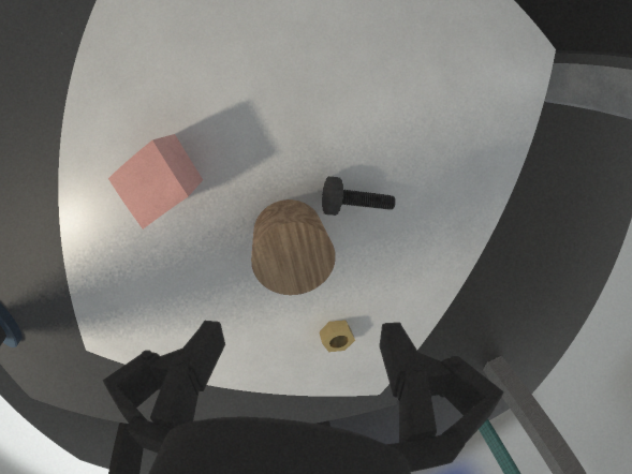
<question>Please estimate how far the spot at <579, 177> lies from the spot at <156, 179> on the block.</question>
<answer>Approximately 86.3 inches.</answer>
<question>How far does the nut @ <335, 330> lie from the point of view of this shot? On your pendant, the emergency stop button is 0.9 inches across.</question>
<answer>Around 10.2 inches.</answer>
